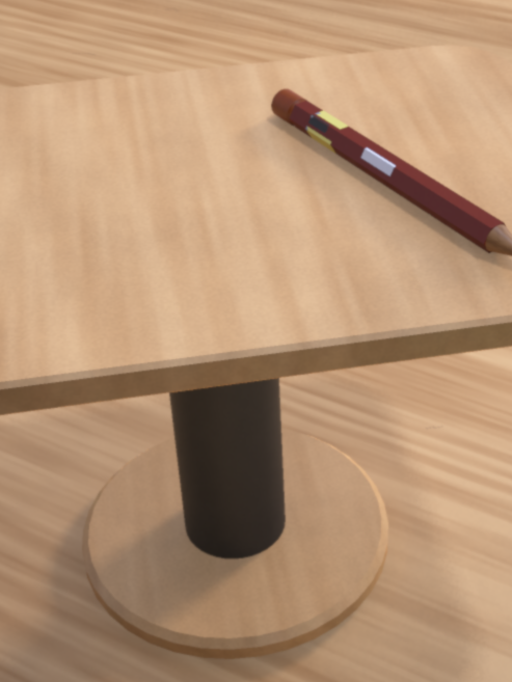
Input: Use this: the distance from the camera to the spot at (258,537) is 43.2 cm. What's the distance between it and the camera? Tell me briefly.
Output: Depth: 43.2 cm.
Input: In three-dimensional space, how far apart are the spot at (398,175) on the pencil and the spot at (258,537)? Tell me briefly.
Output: Straight line: 14.8 cm.
